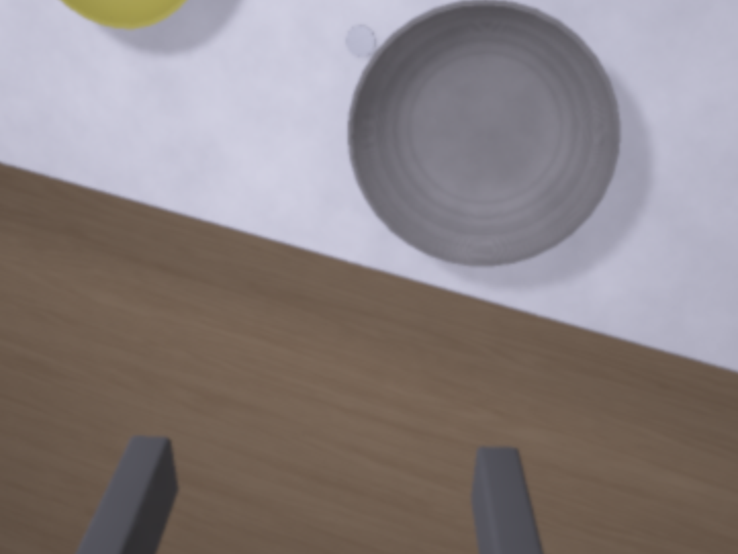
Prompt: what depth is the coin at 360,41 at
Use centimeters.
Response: 42

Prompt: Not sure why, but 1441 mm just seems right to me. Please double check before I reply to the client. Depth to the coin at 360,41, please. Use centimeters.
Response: 42

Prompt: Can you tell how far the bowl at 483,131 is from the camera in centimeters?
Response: 42.2

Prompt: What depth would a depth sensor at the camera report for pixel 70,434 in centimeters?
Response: 168.3

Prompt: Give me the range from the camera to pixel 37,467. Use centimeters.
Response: 177.3

